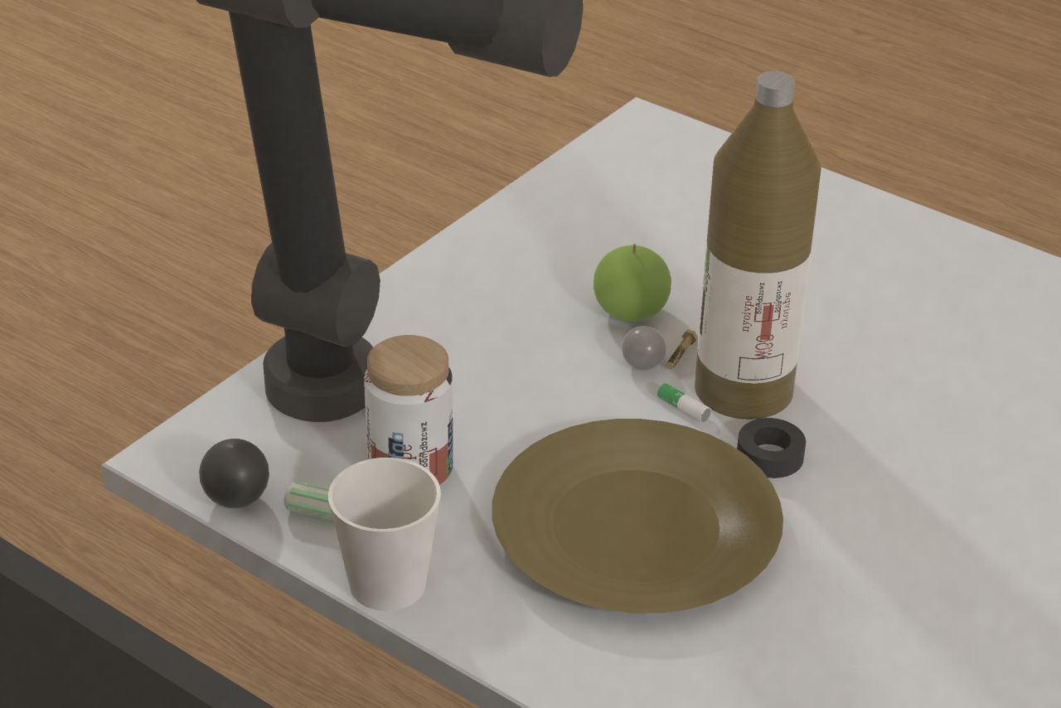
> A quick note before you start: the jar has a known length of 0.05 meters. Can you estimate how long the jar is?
0.05 meters
